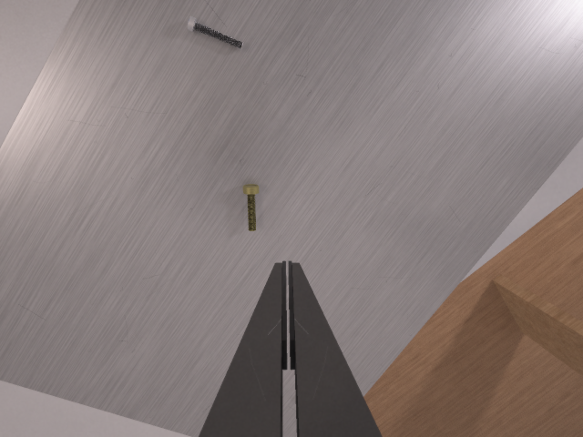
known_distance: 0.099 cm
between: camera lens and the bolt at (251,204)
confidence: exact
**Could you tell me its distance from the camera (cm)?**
I think there's been a mix-up: it looks like 22.7 cm, not 0.099 cm.

